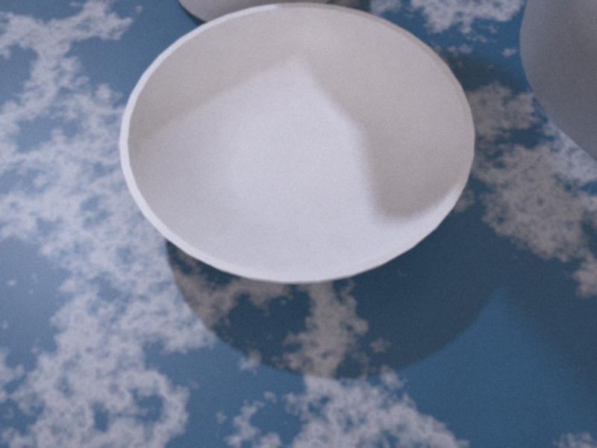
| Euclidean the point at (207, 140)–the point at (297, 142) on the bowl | 3.8 centimetres |
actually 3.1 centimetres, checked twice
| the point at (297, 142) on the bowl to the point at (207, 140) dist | 3.1 centimetres |
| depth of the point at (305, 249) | 24.5 centimetres |
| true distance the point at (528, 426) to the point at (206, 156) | 13.4 centimetres |
